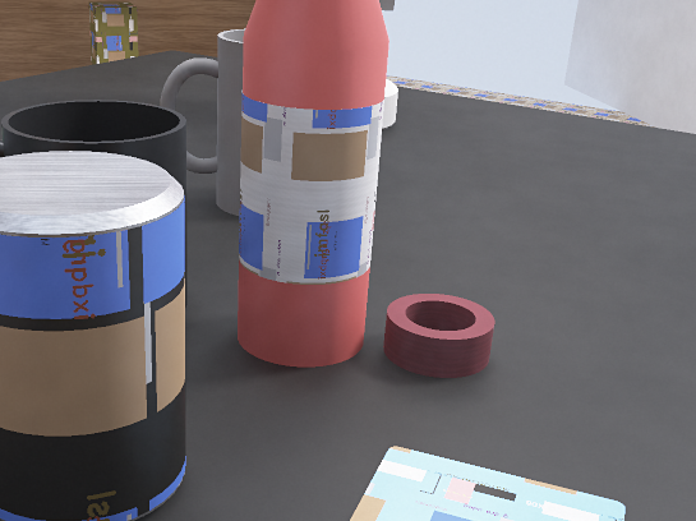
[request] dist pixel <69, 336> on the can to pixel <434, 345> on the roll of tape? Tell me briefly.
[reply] Roughly 0.186 m.
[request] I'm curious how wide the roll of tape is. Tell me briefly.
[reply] Around 0.046 m, I'd say.
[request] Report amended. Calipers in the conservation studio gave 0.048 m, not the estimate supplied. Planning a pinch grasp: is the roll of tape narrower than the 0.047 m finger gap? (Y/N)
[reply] N
